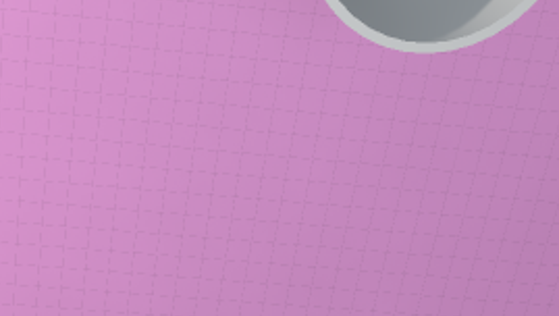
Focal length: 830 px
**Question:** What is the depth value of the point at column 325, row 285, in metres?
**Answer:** 0.395 m

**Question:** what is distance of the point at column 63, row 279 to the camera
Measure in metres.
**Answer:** 0.371 m

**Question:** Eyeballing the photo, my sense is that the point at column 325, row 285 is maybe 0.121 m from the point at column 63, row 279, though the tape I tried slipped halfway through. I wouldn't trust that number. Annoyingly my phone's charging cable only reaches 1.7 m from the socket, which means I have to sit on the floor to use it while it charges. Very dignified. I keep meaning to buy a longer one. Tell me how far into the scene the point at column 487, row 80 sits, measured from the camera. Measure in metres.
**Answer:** 0.371 m

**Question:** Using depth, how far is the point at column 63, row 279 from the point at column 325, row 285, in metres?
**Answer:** 0.122 m

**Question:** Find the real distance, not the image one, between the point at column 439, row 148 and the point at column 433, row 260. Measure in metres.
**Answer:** 0.056 m

